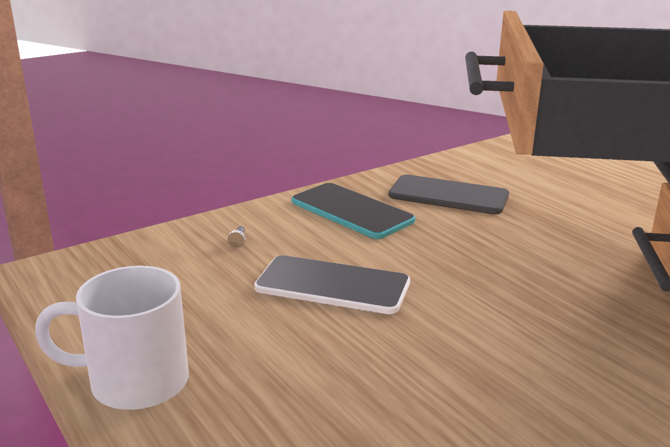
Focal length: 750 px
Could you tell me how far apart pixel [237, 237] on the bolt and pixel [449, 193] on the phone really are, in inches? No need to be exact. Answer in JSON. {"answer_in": 11}
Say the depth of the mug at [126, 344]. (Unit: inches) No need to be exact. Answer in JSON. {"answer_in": 22}
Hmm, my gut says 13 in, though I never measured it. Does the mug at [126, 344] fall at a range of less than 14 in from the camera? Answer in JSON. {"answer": false}
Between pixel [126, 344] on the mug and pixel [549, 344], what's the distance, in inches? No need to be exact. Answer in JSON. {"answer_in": 14}
